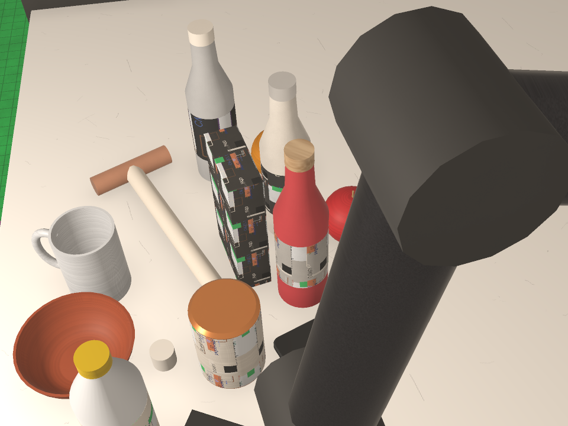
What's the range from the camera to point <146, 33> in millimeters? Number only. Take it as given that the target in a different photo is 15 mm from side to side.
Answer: 1262
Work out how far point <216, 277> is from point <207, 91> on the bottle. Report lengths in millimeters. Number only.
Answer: 225
